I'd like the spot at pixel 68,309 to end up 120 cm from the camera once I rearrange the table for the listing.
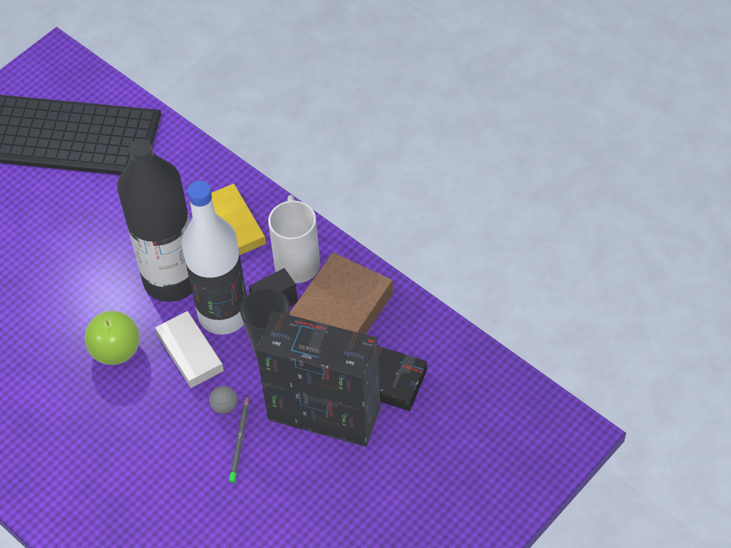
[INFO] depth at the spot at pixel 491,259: 303 cm.
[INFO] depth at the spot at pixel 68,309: 227 cm.
